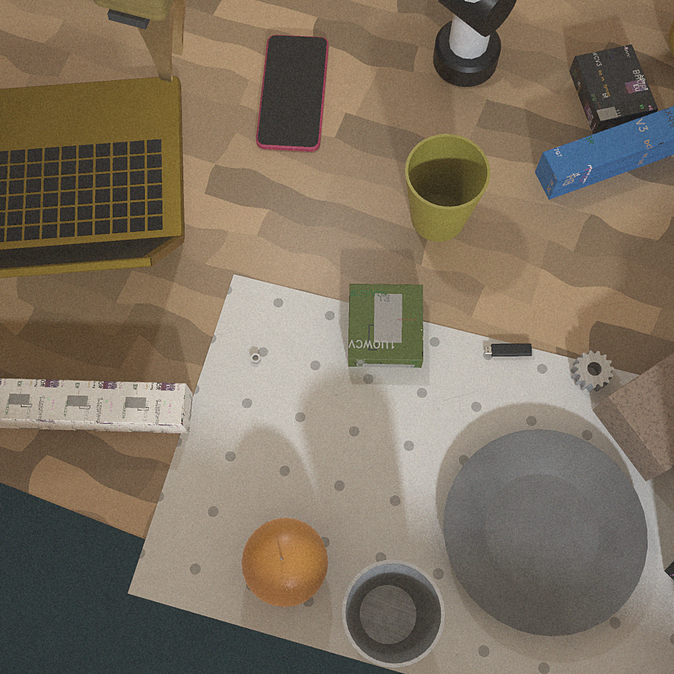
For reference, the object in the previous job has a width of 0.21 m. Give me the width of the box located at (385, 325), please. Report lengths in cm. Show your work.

Depth ≈ 88.1 cm
Edge pixels: (348, 325), (422, 326)
Span in pixels = √((422 − 348)² + (326 − 325)²) = 74 px
Focal length ≈ 870 px
Actual span = depth × span in pixels ÷ focal length = 88.1 × 74 ÷ 870 = 7.5 cm
